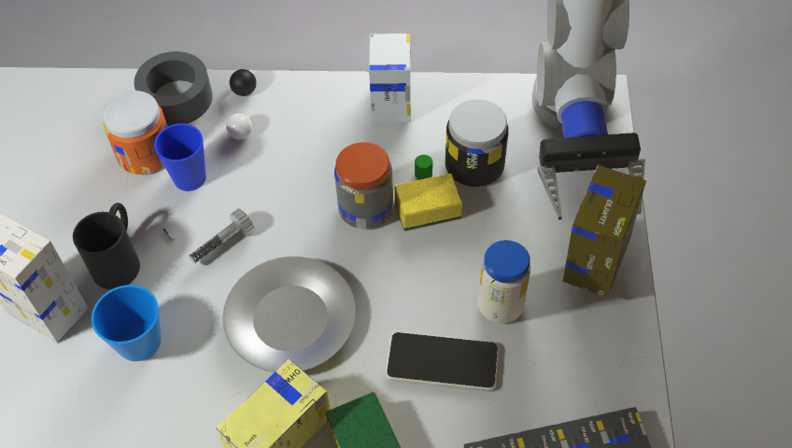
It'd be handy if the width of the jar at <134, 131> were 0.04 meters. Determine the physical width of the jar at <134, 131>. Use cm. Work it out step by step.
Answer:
Depth ≈ 143.5 cm
Opposite edges: (109, 142), (165, 123)
Apparent span = sqrt((165 - 109)^2 + (142 - 123)^2) = 59 px
Focal length ≈ 990 px
Physical span = depth * apparent span / focal length = 143.5 * 59 / 990 = 8.6 cm
